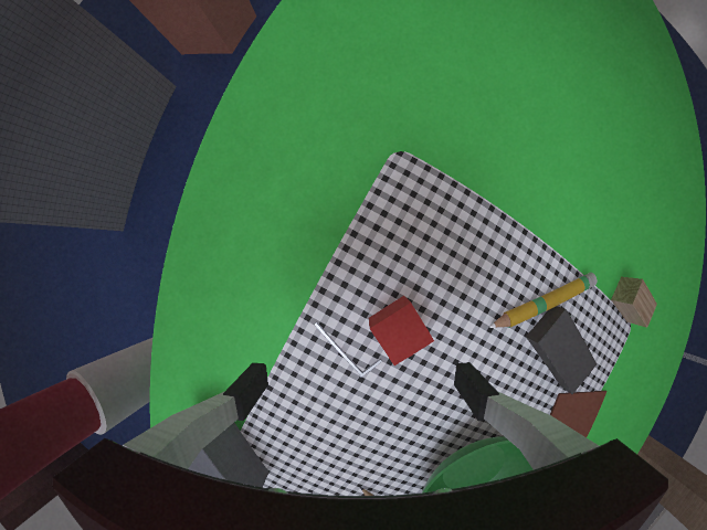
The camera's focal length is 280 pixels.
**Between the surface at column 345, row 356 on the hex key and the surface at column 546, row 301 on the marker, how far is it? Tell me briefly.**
Somewhere around 0.165 metres.

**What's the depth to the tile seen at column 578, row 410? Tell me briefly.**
About 0.197 metres from the camera.

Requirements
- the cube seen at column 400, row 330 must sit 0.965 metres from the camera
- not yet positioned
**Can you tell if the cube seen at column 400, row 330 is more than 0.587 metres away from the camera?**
No

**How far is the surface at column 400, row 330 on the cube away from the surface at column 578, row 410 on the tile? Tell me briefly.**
Around 0.233 metres, point to point.

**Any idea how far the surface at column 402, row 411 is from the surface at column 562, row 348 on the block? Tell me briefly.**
~0.144 metres

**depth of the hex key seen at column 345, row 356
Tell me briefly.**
The depth is 0.203 metres.

